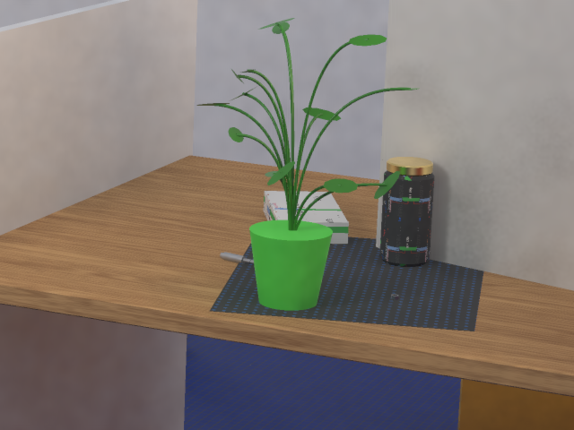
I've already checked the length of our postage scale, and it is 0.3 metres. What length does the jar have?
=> 0.16 metres
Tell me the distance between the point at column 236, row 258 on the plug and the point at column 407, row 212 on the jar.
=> 0.25 metres
